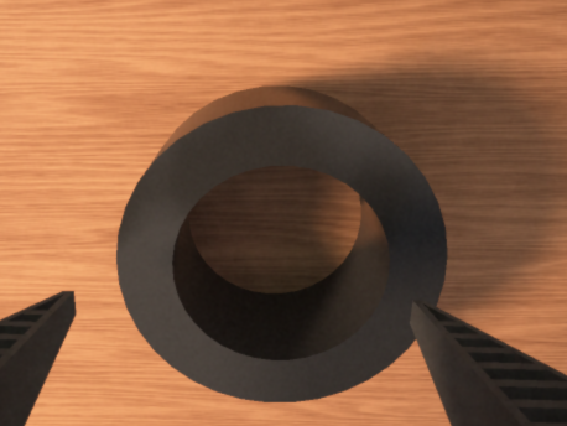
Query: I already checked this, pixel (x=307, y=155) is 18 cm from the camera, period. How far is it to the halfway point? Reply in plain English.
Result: It works out to 9 cm.
